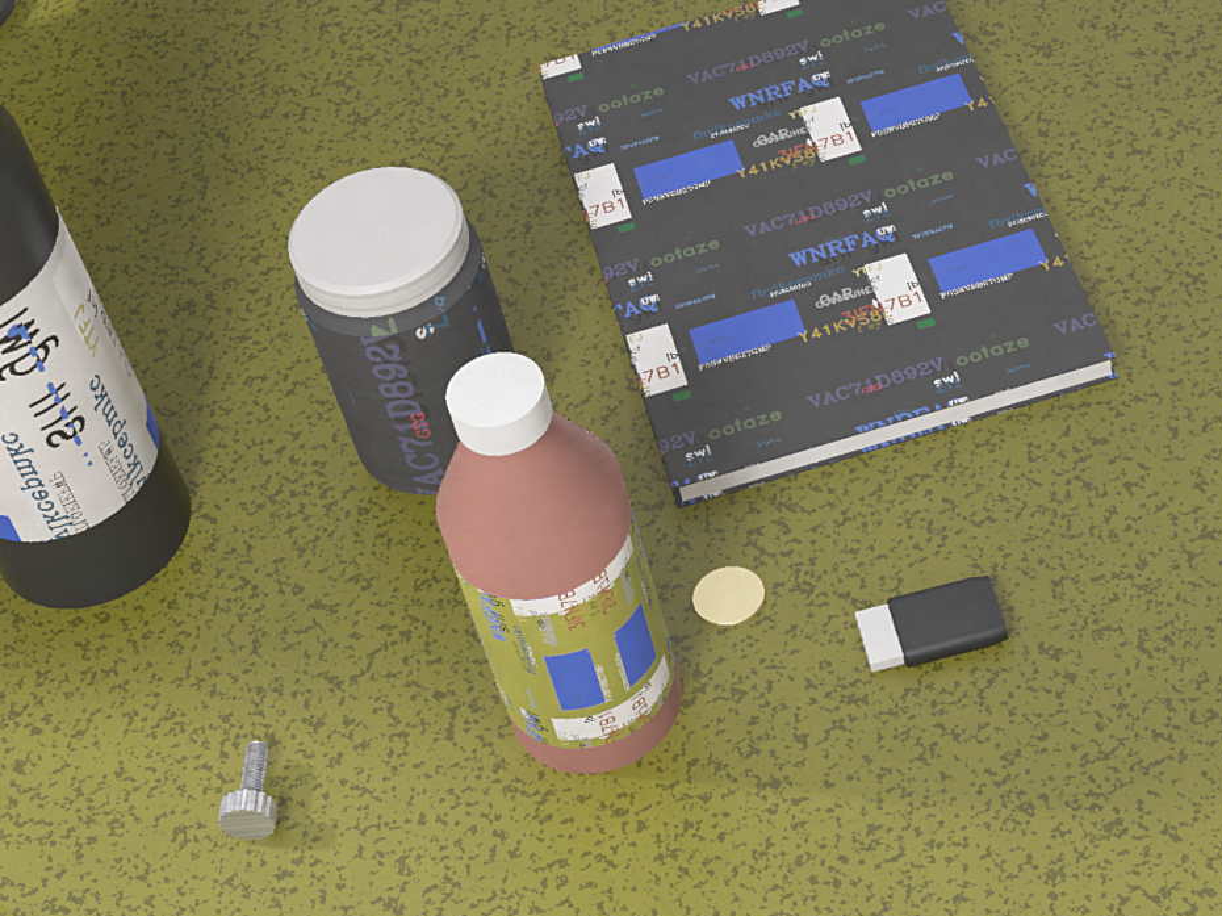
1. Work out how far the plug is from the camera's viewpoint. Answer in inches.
38 in.
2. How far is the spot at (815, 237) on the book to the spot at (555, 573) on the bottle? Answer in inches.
10 in.
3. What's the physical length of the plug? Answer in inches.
2 in.
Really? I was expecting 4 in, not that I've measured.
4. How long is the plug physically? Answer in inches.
2 in.
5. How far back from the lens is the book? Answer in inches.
43 in.
